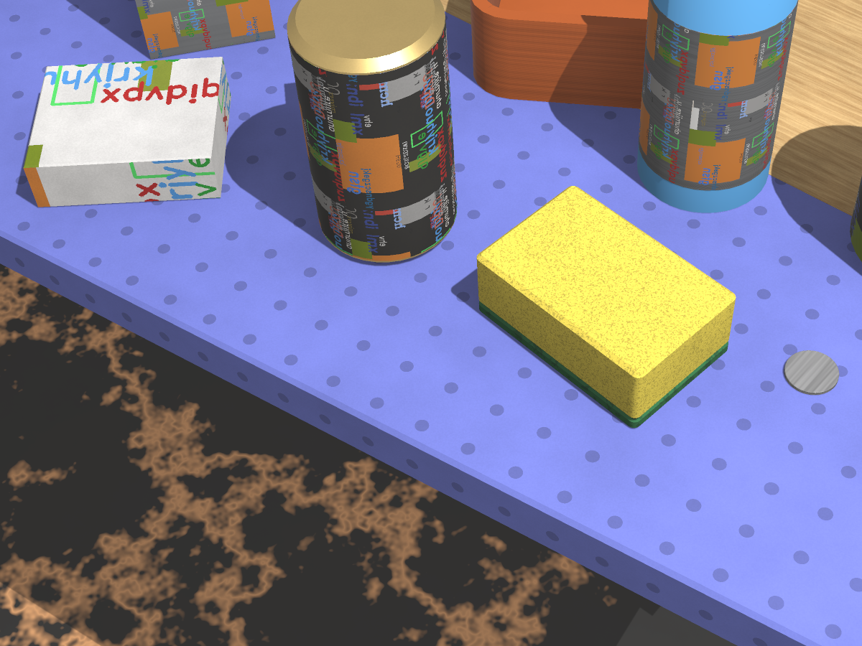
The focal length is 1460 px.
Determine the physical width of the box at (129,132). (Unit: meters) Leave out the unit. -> 0.096
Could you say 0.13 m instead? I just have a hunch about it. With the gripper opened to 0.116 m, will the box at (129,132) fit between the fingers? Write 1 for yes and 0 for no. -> 1
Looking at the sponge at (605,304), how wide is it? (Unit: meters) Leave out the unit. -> 0.07
